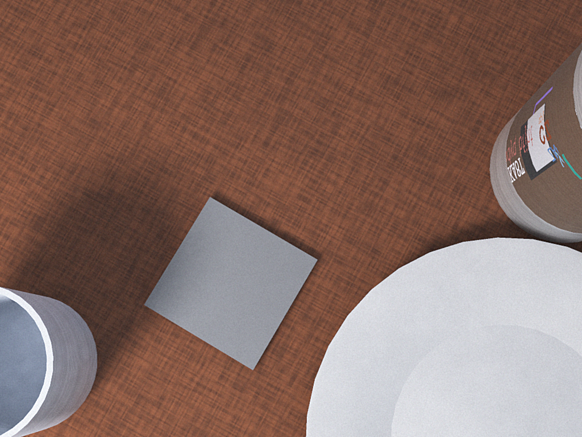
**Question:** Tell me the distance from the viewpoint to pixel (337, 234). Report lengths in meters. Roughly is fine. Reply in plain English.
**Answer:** The depth of pixel (337, 234) is 0.5 m.

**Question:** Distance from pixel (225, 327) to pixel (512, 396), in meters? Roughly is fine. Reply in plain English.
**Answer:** Pixel (512, 396) and pixel (225, 327) are 0.17 m apart.

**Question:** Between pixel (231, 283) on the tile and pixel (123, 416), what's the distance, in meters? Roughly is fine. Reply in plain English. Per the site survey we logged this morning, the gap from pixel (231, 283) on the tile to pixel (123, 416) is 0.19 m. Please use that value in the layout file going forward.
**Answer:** Measured in 3D, the distance from pixel (231, 283) on the tile to pixel (123, 416) is 0.19 m.

